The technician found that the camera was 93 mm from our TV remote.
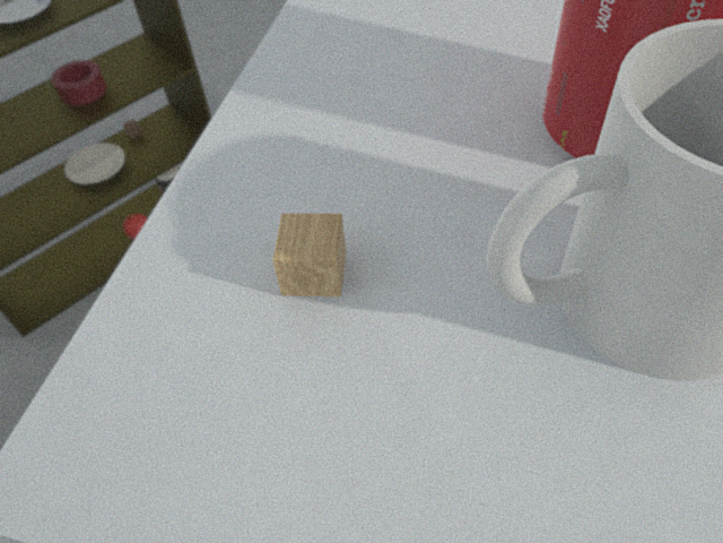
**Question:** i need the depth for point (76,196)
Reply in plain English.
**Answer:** Relative to the camera, point (76,196) sits at a depth of 1711 mm.

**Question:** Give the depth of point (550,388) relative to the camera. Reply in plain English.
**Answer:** The camera is separated from point (550,388) by 229 mm.

